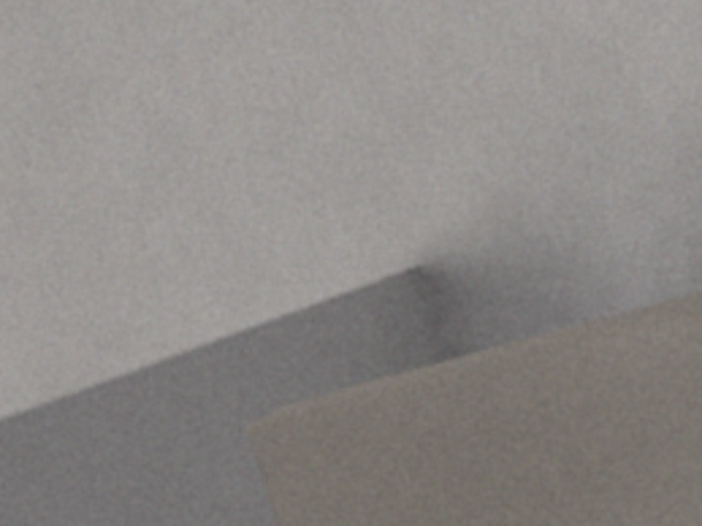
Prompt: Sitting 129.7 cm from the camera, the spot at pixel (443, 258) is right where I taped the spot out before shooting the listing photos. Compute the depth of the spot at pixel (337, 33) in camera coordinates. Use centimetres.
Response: The z-distance from the camera to the spot at pixel (337, 33) is 130.7 cm.

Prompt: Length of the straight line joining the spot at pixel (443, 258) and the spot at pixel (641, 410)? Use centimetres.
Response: A straight line from the spot at pixel (443, 258) to the spot at pixel (641, 410) would be 89.7 cm long.

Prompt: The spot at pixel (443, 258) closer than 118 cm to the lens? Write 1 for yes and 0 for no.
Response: 0

